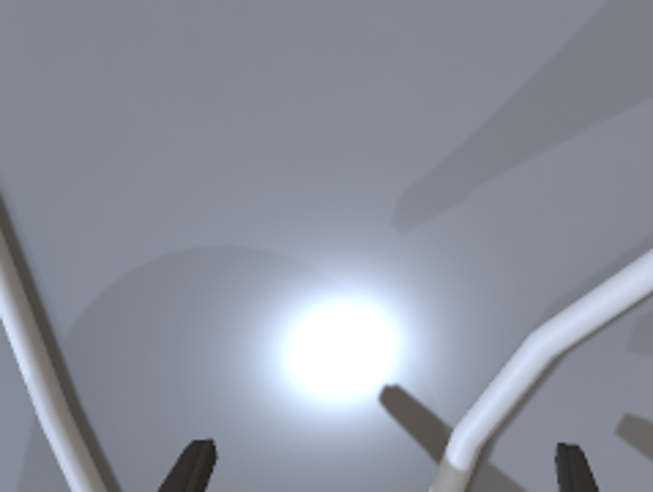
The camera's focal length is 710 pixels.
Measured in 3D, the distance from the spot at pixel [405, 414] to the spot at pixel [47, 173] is 99 millimeters.
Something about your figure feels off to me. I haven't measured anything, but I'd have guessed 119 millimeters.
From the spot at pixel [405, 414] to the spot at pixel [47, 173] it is 99 millimeters.
